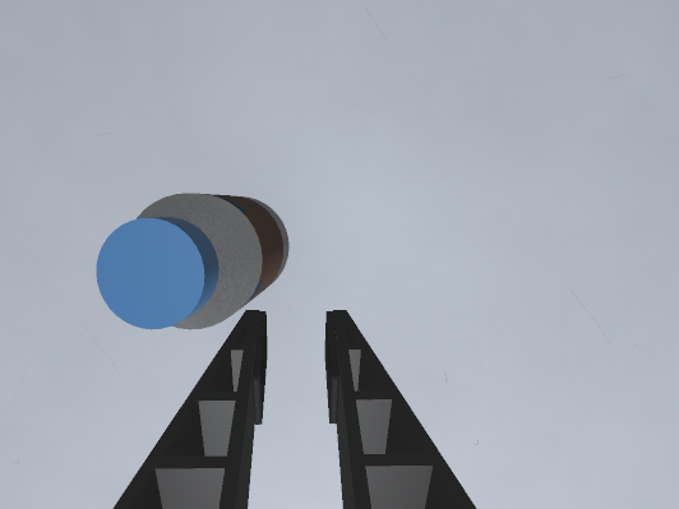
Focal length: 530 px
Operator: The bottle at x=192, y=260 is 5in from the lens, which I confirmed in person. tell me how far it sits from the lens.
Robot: 5in.
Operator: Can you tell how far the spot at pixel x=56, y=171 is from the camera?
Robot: 9in.
